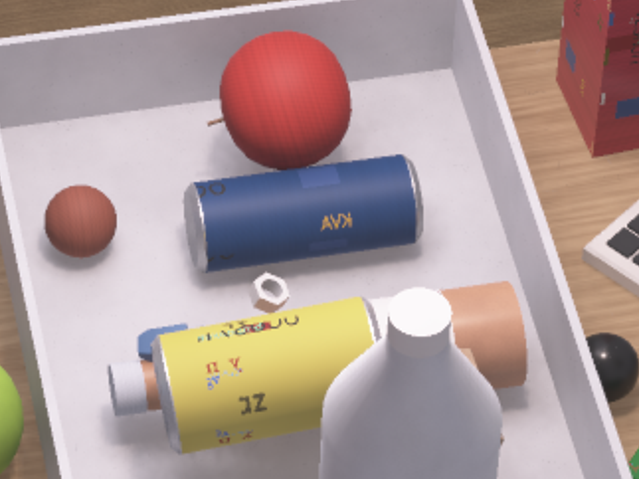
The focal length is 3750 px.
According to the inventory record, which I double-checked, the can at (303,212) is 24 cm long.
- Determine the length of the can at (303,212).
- 24 cm
